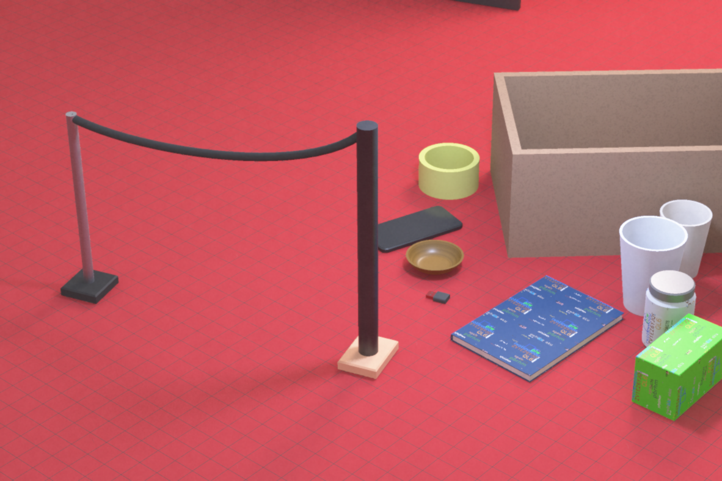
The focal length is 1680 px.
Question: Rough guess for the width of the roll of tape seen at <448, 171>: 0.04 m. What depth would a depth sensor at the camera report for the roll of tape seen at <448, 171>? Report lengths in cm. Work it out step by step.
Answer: Actual span ≈ 9.0 cm
Endpoints: (419, 170), (478, 172)
Apparent span = √((478 − 419)² + (172 − 170)²) = 59 px
Distance = focal length × actual span ÷ apparent span = 1680 × 9.0 ÷ 59 = 256.3 cm
